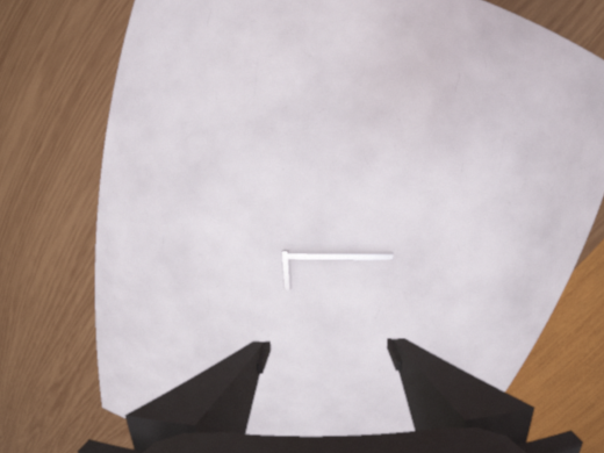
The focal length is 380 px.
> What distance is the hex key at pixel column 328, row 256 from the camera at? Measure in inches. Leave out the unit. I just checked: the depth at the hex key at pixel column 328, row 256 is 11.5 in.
11.5
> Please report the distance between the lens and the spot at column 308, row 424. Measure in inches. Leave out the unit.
14.1
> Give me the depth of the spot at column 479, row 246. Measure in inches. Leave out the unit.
11
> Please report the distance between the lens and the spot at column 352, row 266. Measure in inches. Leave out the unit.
11.8
